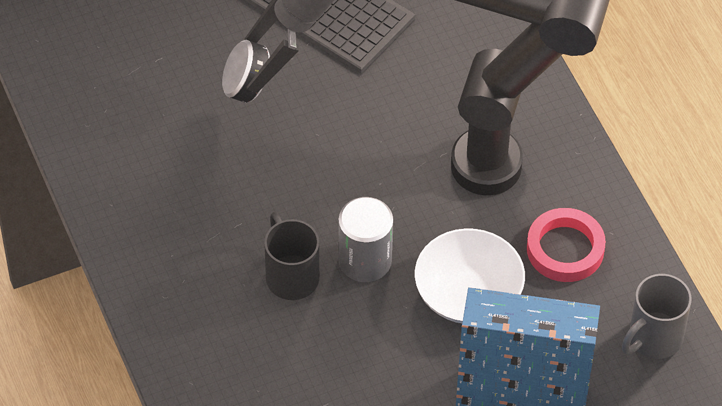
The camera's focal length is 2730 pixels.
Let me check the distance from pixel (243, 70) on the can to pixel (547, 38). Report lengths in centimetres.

50 centimeters

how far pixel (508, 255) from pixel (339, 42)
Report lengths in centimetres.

45 centimeters

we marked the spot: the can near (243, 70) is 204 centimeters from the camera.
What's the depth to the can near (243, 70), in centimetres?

204 centimeters

